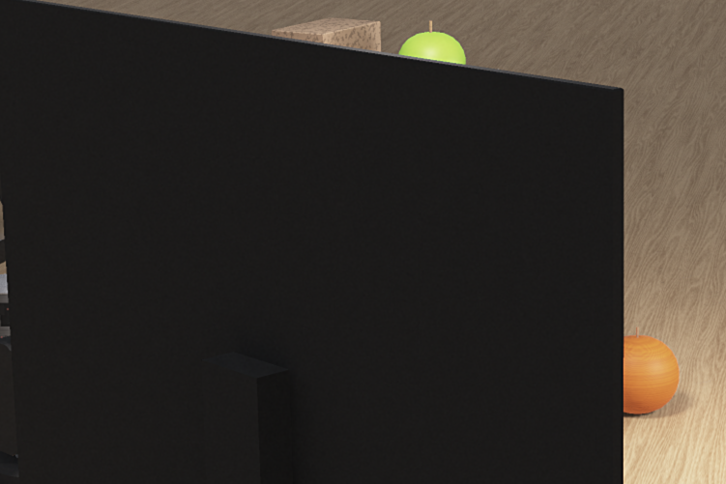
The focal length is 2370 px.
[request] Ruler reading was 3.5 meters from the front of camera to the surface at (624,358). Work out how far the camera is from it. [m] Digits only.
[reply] 3.5
